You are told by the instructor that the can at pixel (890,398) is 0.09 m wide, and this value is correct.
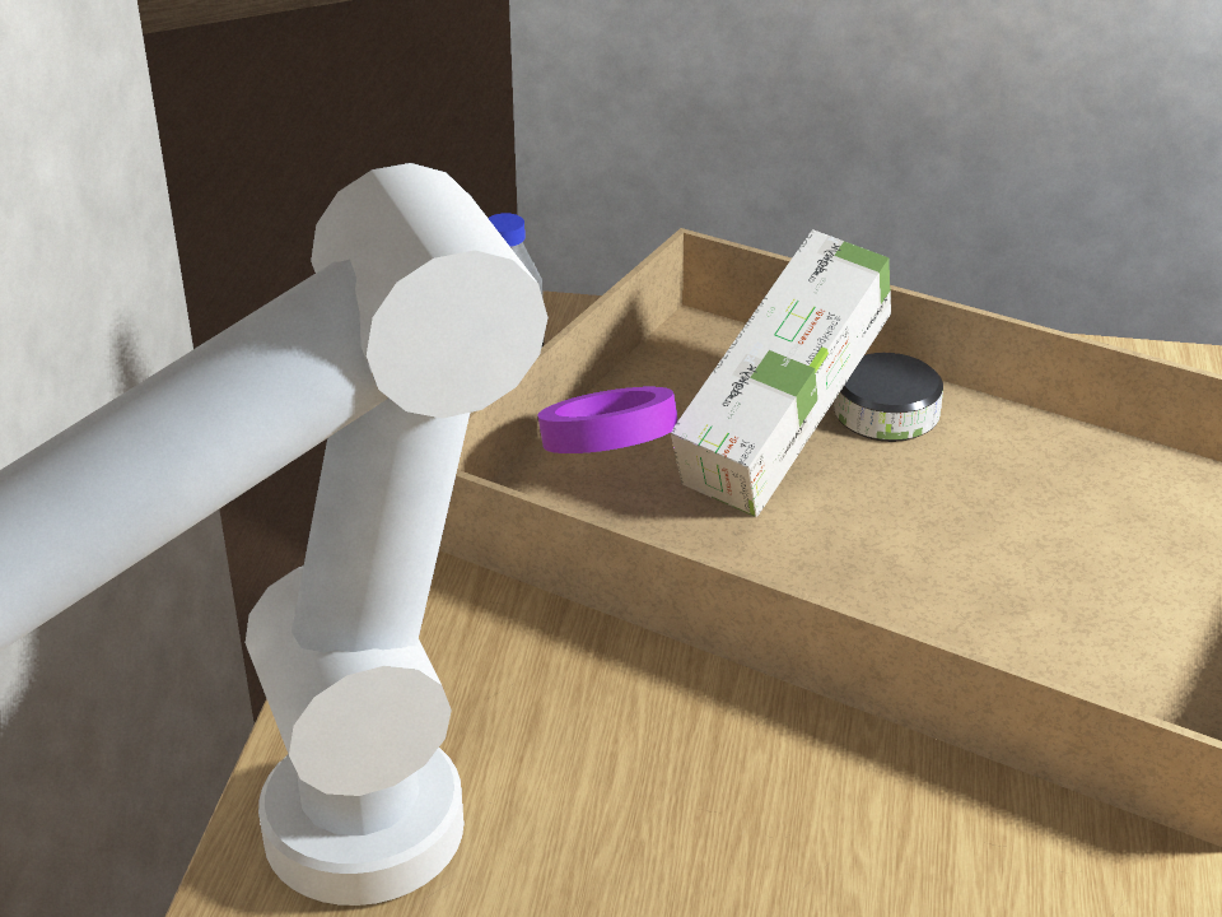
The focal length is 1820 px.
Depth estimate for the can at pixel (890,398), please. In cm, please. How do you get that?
Real size = 9.0 cm (your figure)
Edges: (842, 390), (941, 404)
Apparent size = sqrt((941 - 842)**2 + (404 - 390)**2) = 100 px
Distance = focal length * real size / apparent size = 1820 * 9.0 / 100 = 163.8 cm
